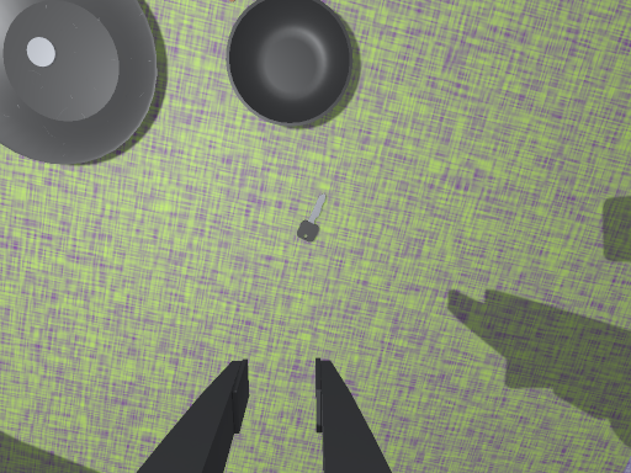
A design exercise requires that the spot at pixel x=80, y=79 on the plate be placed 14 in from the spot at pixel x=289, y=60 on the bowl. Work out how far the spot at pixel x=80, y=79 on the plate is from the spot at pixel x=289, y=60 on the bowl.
Roughly 7.8 in
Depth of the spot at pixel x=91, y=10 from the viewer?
Roughly 14.8 in
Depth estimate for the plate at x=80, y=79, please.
Roughly 15.3 in
